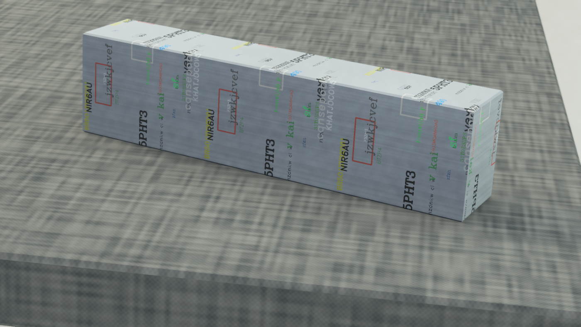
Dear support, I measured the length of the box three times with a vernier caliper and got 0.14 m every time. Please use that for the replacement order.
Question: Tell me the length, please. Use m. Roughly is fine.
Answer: 0.14 m.

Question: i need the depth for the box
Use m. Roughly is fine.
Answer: 0.4 m.

